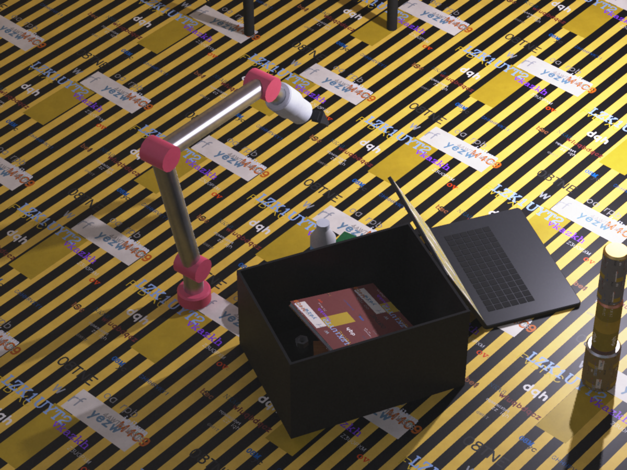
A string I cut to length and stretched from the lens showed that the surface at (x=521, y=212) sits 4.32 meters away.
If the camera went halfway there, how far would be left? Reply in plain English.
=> Going by the figure you gave, it's 2.16 meters.
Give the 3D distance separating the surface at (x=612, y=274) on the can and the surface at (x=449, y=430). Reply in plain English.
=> I get 0.48 meters.
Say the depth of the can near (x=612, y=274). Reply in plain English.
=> The depth is 3.69 meters.
